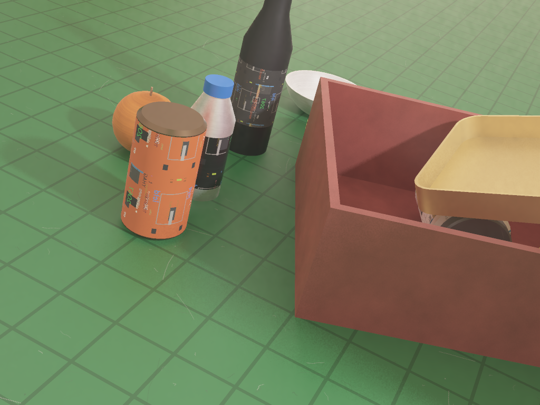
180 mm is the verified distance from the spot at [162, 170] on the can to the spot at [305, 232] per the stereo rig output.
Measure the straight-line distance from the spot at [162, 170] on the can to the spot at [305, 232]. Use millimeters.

No need to estimate: it's 180 mm.

